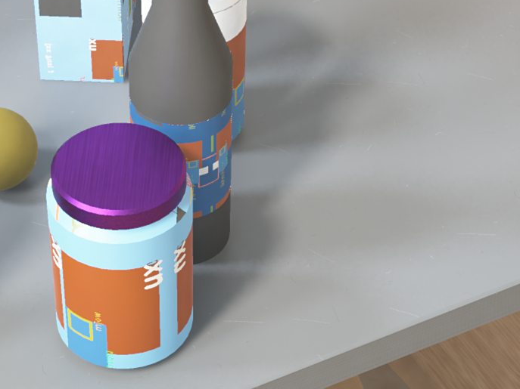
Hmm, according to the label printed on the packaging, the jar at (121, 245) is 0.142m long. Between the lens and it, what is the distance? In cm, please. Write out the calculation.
Physical span: about 14.2 cm (your figure)
Endpoints: (119, 122), (119, 368)
Span in the image = 368 - 122 = 246 px
Focal length: about 1670 px
Depth = focal length * physical span / span in the image = 1670 * 14.2 / 246 = 96.4 cm
